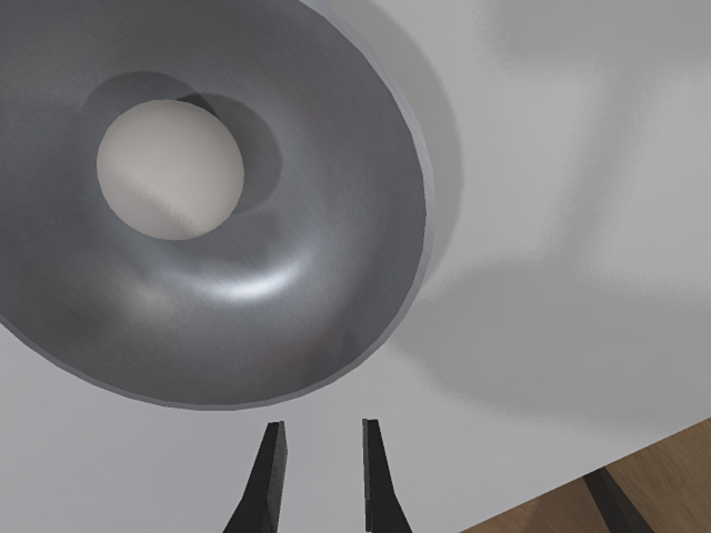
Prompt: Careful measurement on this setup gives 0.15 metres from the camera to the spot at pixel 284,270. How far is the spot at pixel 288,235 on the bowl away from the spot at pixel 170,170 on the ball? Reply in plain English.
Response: I get 0.047 metres.

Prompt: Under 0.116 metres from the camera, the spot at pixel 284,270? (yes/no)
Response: no

